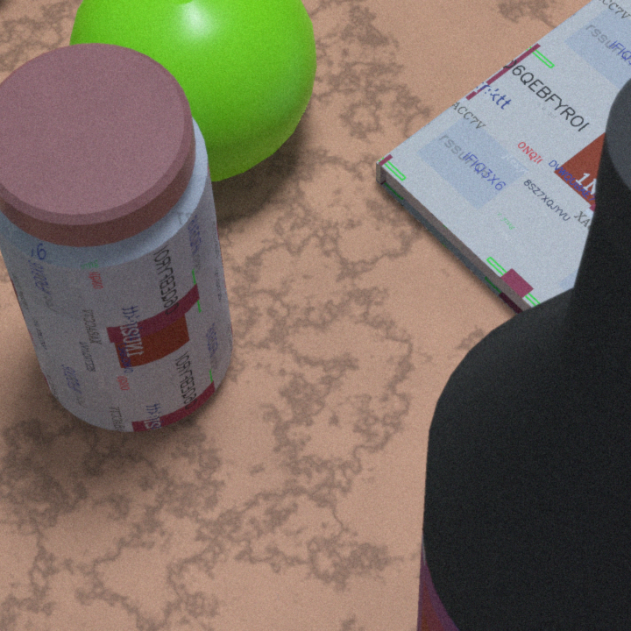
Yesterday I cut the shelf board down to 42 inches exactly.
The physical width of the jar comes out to 2.3 inches.
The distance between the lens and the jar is 19.2 inches.
